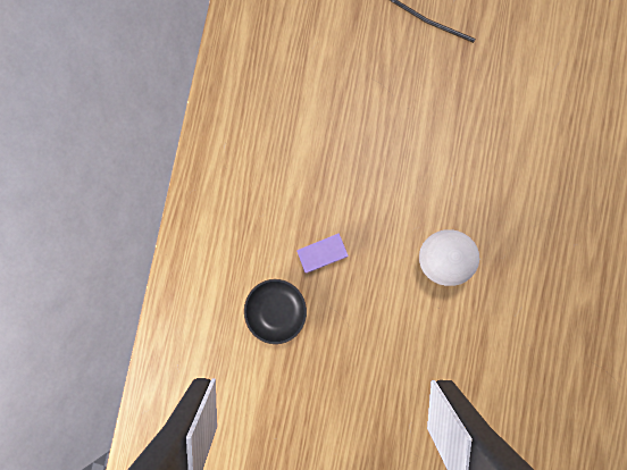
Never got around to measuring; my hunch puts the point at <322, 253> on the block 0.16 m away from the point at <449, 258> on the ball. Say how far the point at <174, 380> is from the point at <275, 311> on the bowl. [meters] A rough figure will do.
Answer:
0.16
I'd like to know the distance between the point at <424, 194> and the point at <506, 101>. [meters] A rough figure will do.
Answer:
0.15
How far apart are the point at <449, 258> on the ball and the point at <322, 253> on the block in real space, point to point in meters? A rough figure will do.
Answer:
0.14
